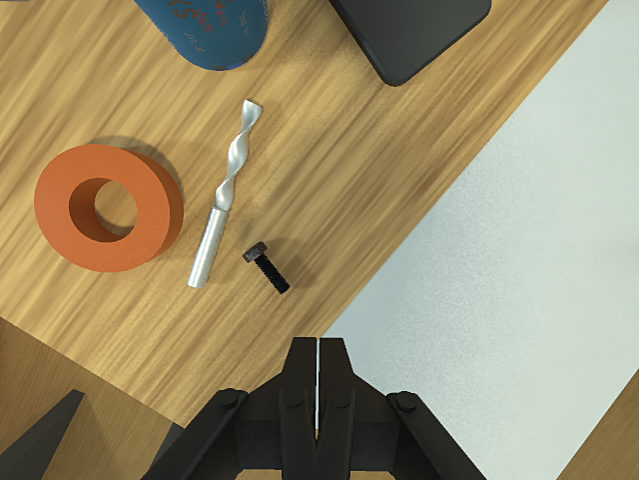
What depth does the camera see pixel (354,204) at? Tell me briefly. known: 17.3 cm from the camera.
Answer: 17.3 cm, going by the figure you gave.
